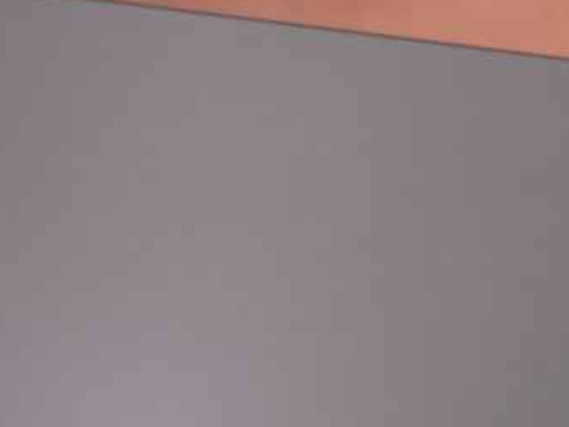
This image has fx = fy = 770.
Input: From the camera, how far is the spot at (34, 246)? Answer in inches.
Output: 14.4 inches
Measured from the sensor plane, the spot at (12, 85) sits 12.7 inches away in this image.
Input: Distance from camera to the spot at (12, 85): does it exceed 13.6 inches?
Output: no
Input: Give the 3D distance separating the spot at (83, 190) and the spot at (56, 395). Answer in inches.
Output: 3.7 inches
